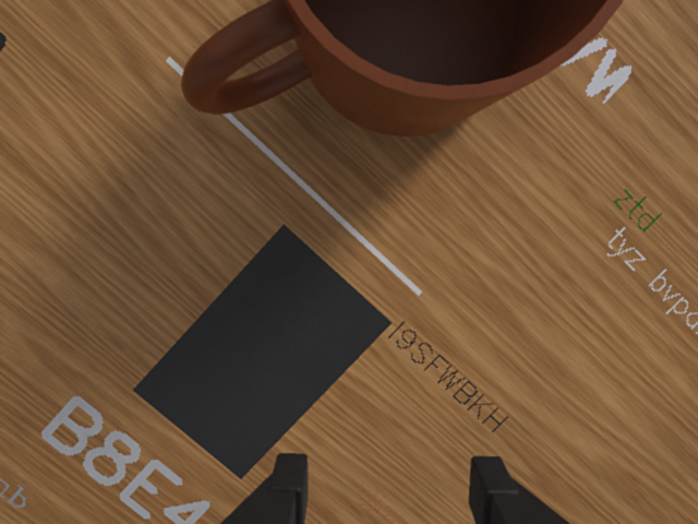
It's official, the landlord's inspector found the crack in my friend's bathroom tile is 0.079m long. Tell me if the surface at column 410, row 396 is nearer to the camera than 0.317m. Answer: yes
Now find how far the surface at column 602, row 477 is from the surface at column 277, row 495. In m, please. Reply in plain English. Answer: 0.172m or so.
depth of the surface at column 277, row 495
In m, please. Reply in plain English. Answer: Estimated at 0.112m.
